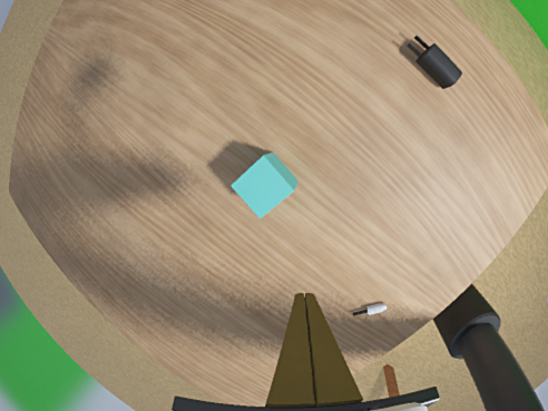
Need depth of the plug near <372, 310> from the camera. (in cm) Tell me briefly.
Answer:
The camera is separated from the plug near <372, 310> by 24.6 cm.
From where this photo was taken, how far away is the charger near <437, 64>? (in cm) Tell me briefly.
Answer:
Along the camera's viewing axis, the charger near <437, 64> is 15.7 cm out.
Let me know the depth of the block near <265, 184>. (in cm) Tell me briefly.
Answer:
The camera is separated from the block near <265, 184> by 19.2 cm.
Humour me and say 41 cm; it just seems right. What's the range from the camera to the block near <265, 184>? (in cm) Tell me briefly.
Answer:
Seen from the camera, the block near <265, 184> lies at a depth of 19.2 cm.
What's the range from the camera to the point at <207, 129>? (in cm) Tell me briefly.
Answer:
The point at <207, 129> is at a depth of 23.5 cm.
